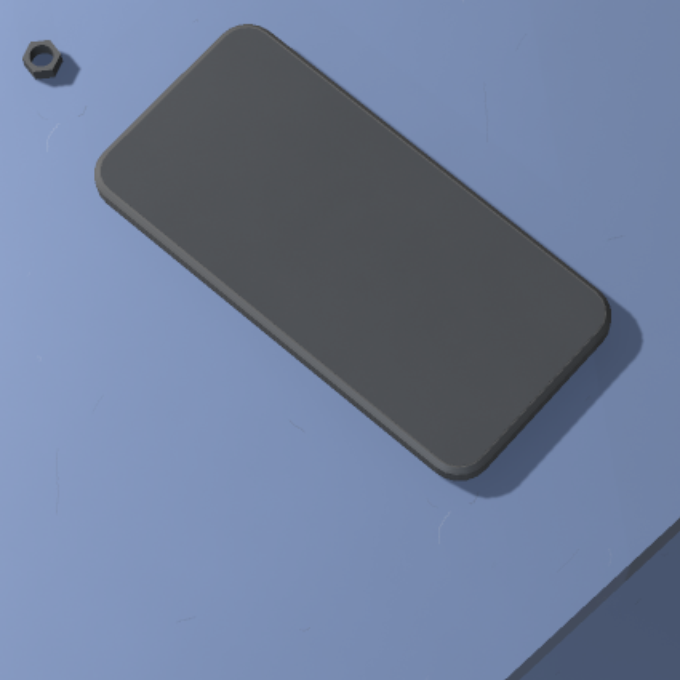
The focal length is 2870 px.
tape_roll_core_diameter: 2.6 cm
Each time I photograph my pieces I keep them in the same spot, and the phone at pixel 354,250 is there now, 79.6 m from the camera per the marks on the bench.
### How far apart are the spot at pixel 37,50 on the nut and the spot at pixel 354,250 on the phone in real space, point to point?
11.3 cm

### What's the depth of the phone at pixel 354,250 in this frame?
That 79.6 m doesn't fit this picture. I'd estimate 79.6 cm.

